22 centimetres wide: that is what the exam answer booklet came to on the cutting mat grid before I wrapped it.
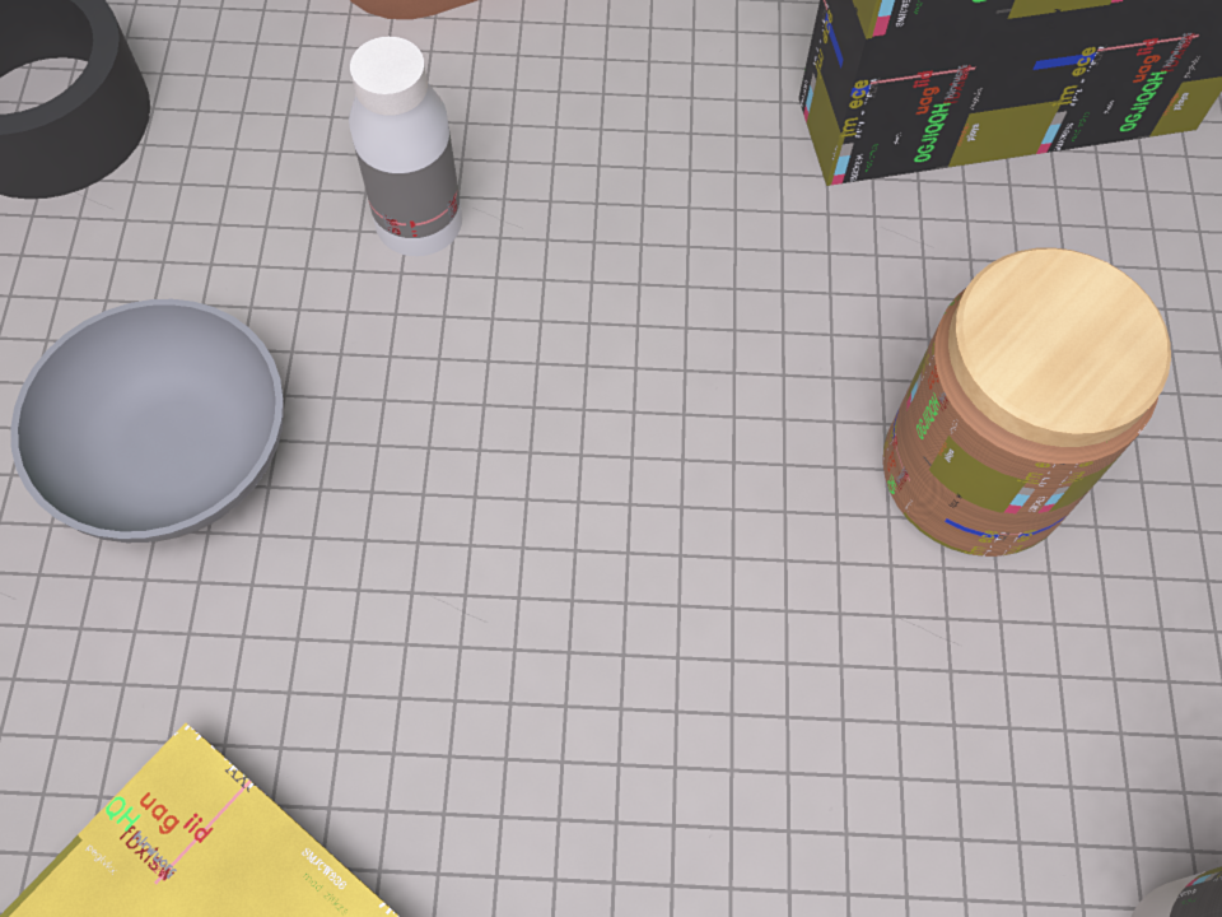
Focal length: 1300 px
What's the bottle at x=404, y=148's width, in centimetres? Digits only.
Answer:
4
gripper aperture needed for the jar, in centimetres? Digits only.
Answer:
8
